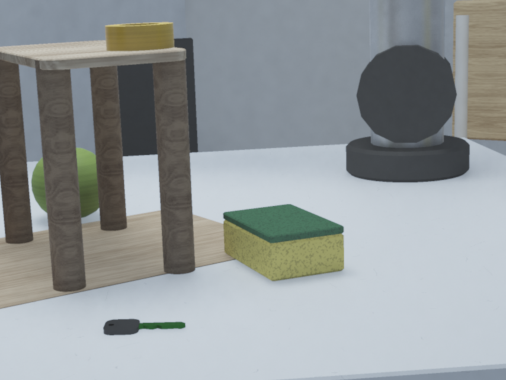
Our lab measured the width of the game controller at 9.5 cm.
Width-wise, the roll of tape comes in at 2.1 cm.
